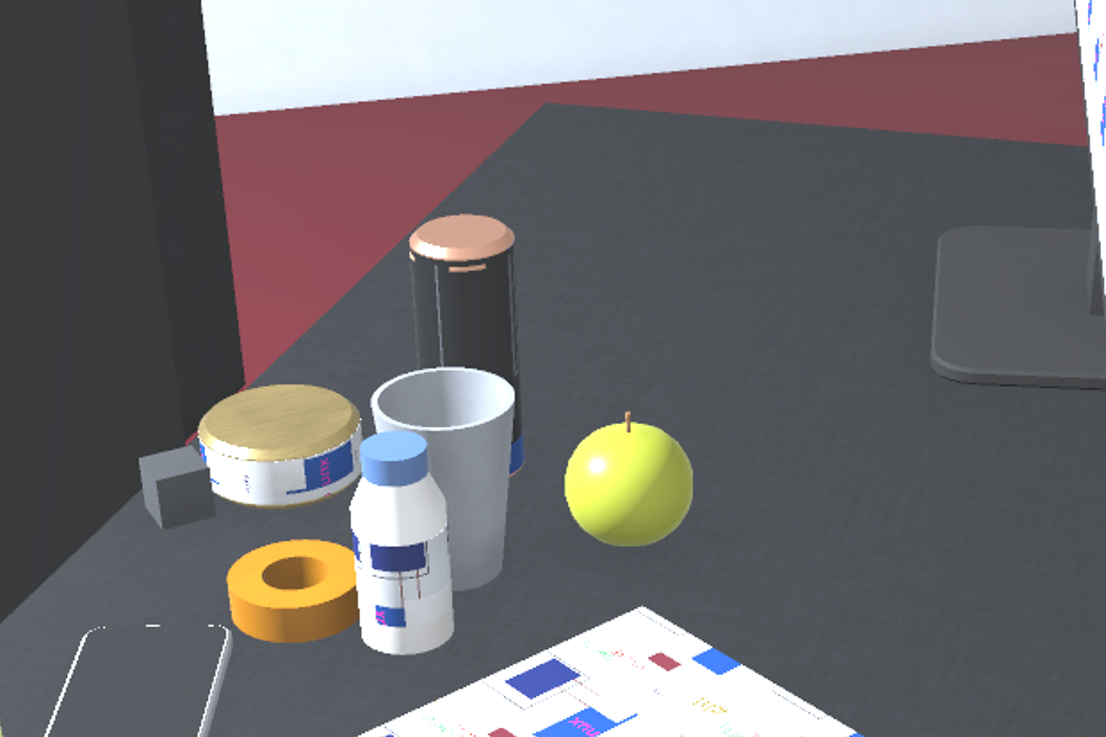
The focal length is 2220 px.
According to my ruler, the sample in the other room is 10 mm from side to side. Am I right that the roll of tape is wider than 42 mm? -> yes
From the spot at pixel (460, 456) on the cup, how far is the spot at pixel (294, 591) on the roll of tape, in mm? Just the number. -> 101
